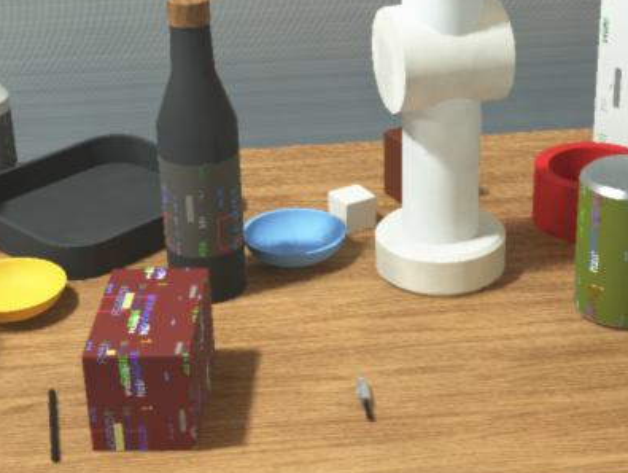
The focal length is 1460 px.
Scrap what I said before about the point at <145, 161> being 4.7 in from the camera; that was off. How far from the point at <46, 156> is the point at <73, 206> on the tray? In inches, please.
roughly 2.4 in
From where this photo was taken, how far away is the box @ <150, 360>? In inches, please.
roughly 35.8 in
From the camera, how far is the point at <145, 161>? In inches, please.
roughly 52.4 in
